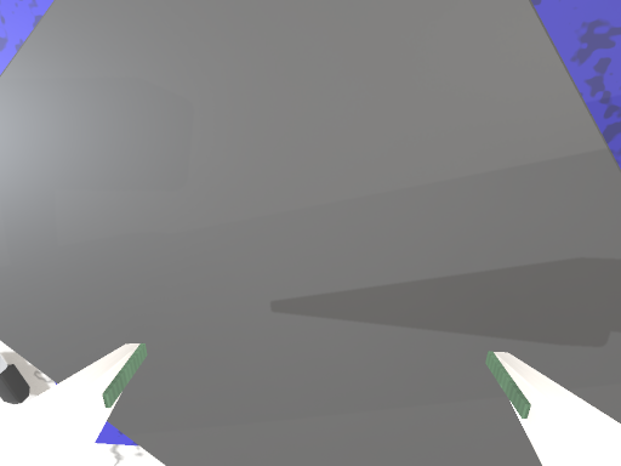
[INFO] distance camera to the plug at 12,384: 9.8 inches
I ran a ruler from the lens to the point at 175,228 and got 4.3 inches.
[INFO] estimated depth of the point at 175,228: 4.3 inches
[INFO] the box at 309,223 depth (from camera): 4.1 inches
